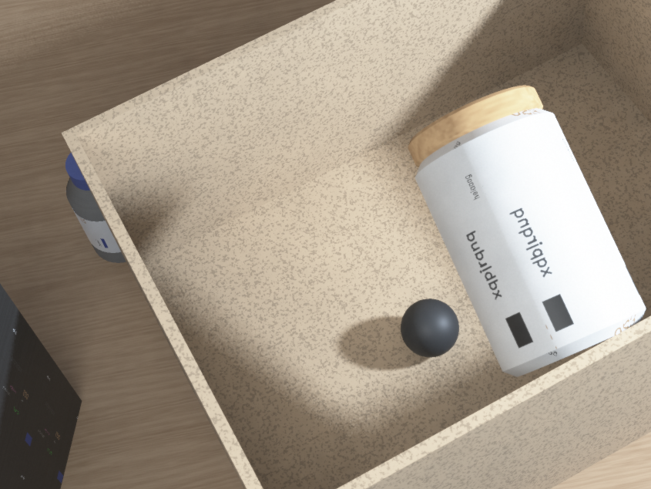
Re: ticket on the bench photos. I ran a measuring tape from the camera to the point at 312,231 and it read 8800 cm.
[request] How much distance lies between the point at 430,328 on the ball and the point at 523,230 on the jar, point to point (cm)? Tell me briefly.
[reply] Estimated: 17.5 cm.
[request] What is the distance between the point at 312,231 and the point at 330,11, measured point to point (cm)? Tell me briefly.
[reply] Looks like 18.2 cm.
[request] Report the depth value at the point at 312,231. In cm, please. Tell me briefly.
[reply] That 8800 cm doesn't fit this picture. I'd estimate 92.9 cm.
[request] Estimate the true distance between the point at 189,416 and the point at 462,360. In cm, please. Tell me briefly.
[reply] Estimated: 19.2 cm.
